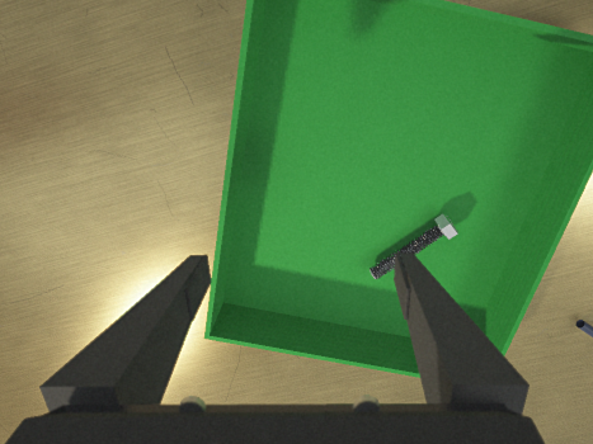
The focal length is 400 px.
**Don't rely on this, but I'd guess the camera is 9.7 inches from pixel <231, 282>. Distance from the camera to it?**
About 9.3 inches

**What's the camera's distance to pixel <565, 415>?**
About 10.4 inches

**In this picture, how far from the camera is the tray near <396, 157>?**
About 7.8 inches

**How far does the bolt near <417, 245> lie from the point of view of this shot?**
About 8.2 inches

